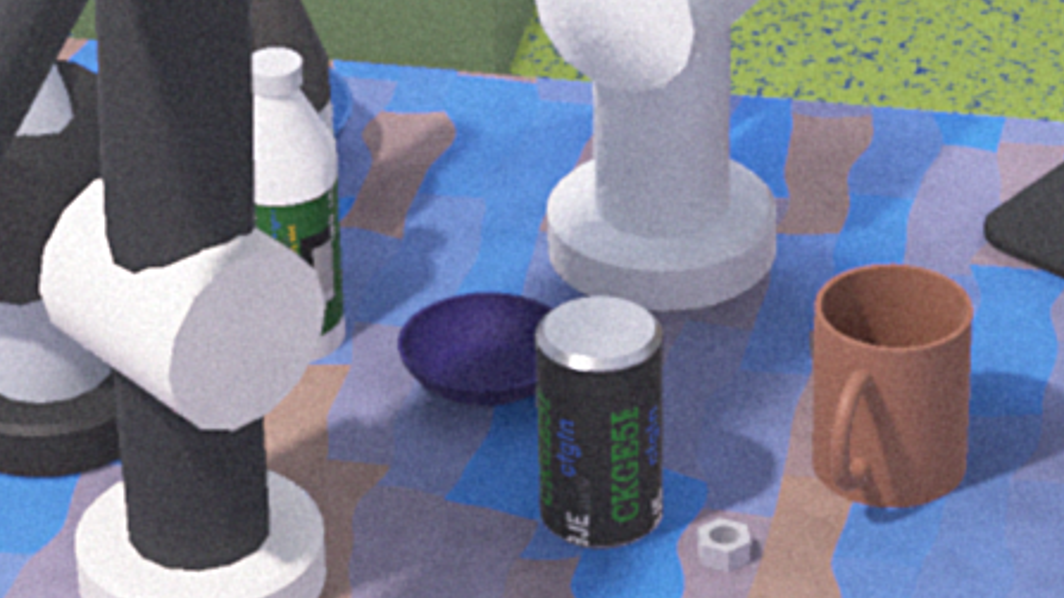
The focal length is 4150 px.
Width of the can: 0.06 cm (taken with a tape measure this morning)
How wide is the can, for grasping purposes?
0.06 cm can't be right. It looks like about 0.06 meters.
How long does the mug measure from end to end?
0.13 meters
